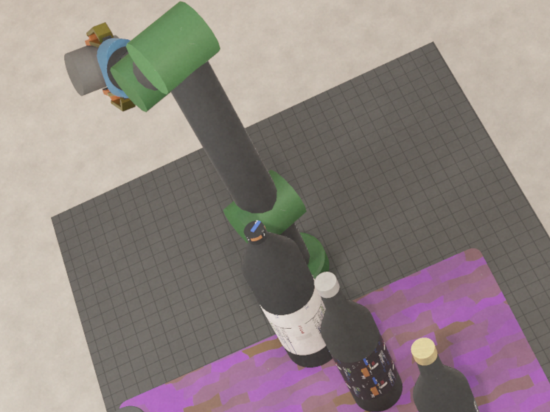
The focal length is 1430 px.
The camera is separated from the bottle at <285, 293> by 7 ft.
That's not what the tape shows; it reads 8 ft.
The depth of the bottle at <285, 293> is 8 ft.
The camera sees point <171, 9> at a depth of 8 ft.
